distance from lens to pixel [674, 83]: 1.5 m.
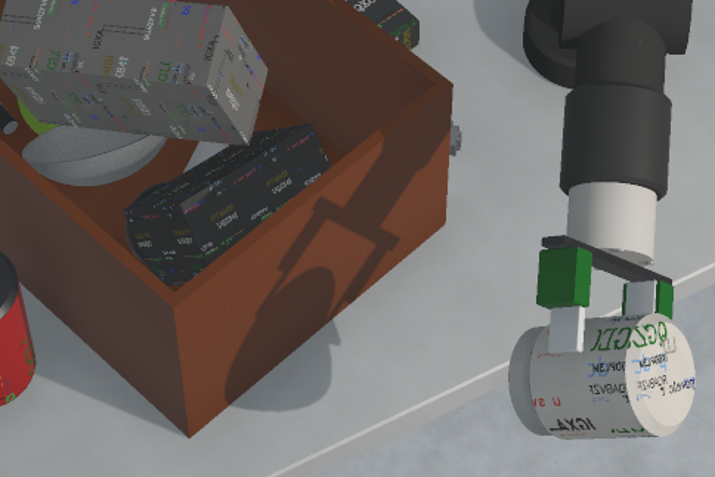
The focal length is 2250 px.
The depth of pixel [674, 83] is 1.5 m.
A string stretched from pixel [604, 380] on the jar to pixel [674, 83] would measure 0.39 m.
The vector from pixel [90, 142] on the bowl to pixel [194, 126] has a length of 0.12 m.
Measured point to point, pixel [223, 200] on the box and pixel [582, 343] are 0.25 m apart.
